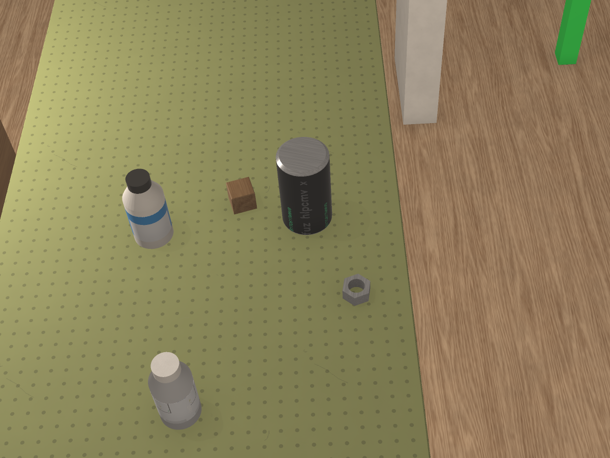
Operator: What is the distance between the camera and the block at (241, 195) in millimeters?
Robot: 1169 millimeters.
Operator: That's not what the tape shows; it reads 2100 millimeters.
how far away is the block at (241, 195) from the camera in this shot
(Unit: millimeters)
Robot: 2100 millimeters.
